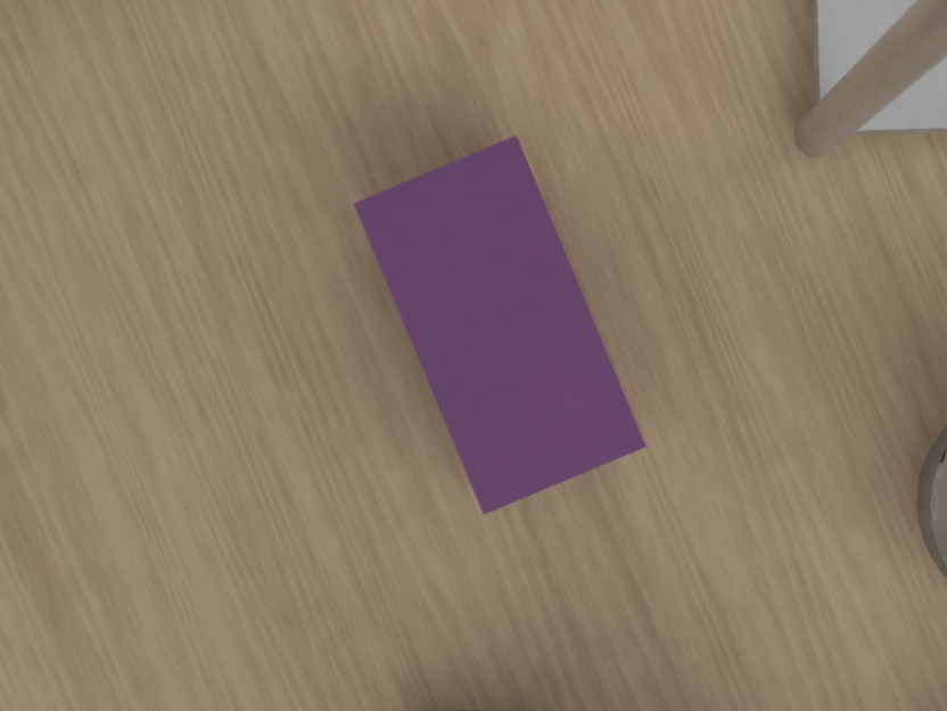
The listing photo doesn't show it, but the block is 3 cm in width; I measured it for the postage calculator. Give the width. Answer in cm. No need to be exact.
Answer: 3 cm
